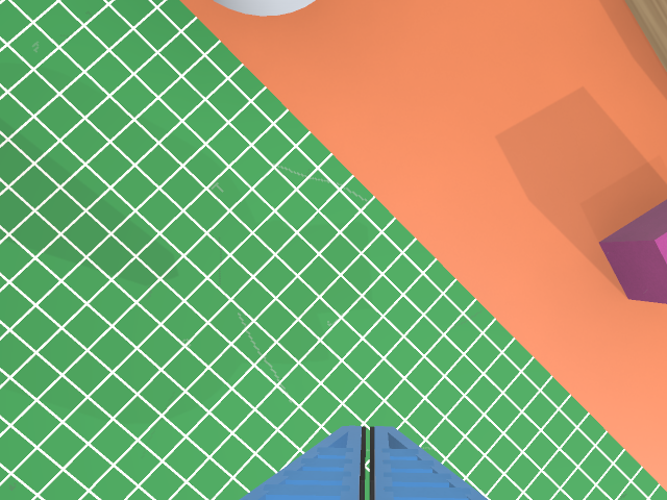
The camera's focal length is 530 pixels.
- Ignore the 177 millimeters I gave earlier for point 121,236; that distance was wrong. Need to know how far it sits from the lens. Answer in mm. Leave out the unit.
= 168
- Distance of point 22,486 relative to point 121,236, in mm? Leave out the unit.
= 79
